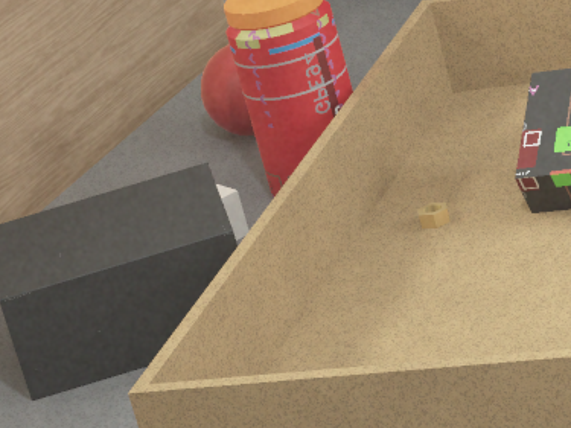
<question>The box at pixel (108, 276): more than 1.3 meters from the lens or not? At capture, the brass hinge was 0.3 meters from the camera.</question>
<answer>Yes.</answer>
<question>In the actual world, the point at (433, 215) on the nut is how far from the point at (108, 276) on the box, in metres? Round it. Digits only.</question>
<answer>0.2</answer>
